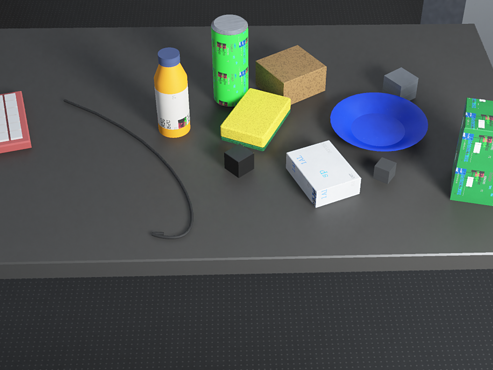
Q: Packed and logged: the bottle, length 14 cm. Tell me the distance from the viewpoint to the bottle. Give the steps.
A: Physical size: about 14.0 cm, as given
Opposite edges: (168, 47), (174, 137)
Size in the image = sqrt((174 - 168)^2 + (137 - 47)^2) = 90 px
Focal length: about 860 px
Distance = focal length * physical size / size in the image = 860 * 14.0 / 90 = 133.8 cm
